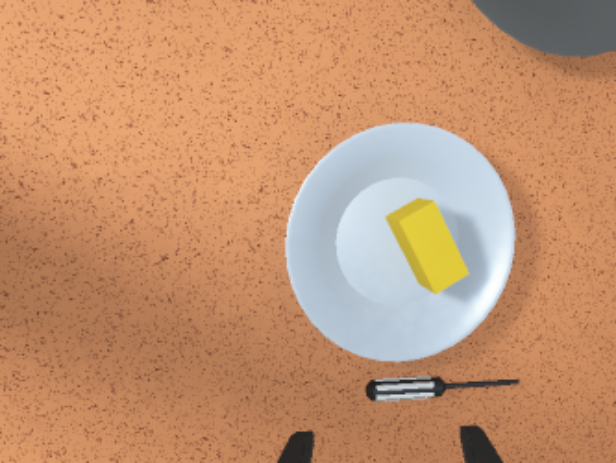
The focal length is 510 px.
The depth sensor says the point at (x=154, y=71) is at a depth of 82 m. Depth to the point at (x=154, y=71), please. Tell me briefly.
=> Roughly 0.3 m. The 82 m figure must have the wrong number or unit.
